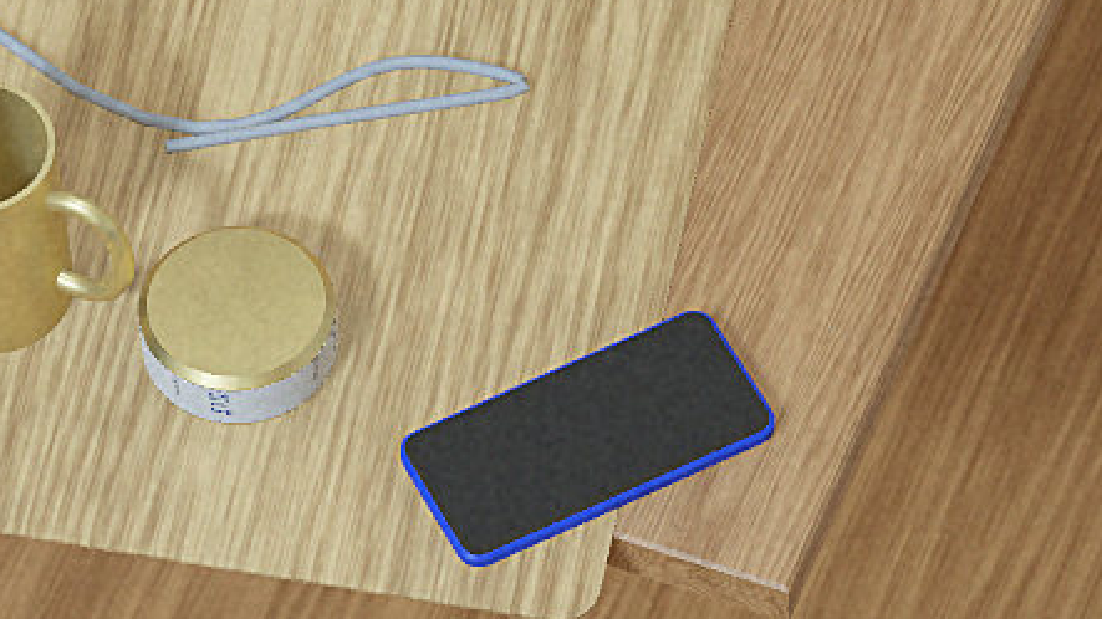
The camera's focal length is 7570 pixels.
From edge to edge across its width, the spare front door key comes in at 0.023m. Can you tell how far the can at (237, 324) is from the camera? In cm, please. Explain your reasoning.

Real size ≈ 8.4 cm
Edge pixels: (140, 325), (337, 325)
Size in pixels = 337 - 140 = 197 px
Depth = focal length · real size / size in pixels = 7570 · 8.4 / 197 = 322.8 cm
